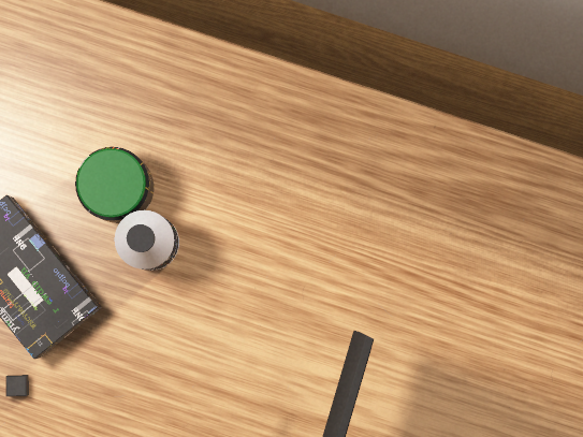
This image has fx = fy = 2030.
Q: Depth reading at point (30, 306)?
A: 7.5 ft
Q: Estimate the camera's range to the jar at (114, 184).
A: 7.4 ft
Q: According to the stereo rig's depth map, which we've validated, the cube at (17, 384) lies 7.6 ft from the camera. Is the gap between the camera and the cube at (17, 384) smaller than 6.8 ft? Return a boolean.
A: false
